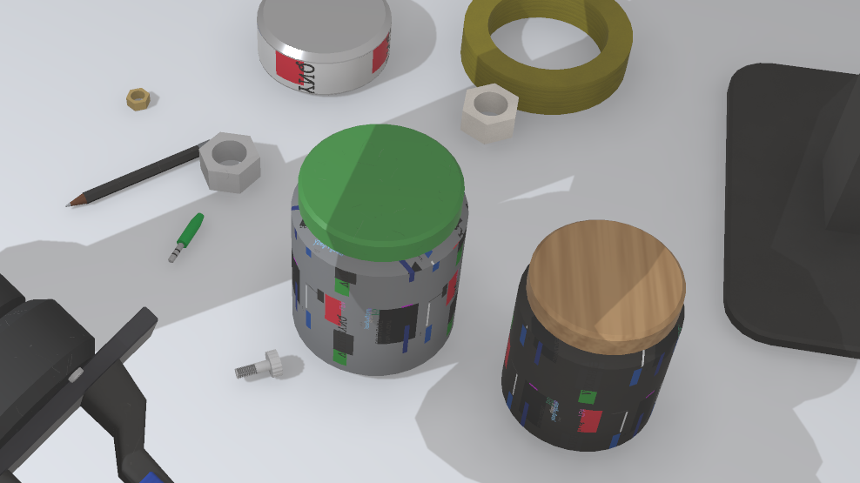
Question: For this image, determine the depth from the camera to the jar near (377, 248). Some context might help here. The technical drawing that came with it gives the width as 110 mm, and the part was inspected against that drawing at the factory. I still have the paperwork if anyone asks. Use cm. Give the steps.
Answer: Physical span ≈ 11.0 cm, as given
Edges: (292, 249), (463, 249)
Span in pixels = 463 − 292 = 171 px
Focal length ≈ 1380 px
Depth = focal length × physical span ÷ span in pixels = 1380 × 11.0 ÷ 171 = 88.8 cm
